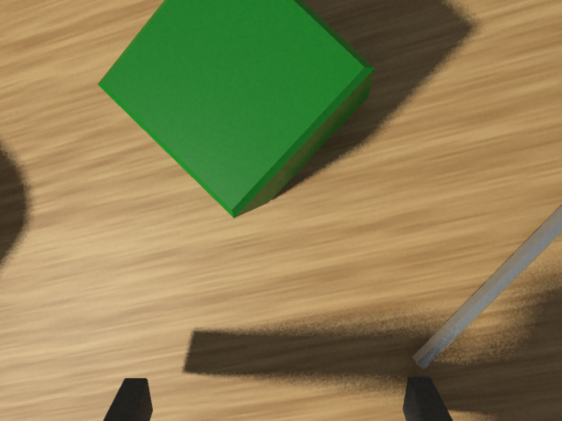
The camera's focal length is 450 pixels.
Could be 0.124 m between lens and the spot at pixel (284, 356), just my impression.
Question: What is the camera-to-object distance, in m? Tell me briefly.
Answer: Close to 0.142 m.

